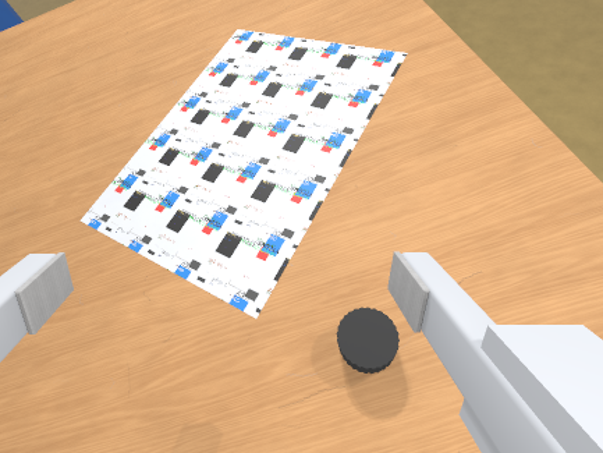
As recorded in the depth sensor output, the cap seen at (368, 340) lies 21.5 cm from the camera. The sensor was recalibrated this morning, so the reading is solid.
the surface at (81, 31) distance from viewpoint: 50.1 cm
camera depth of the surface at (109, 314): 27.1 cm
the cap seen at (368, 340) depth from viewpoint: 21.5 cm
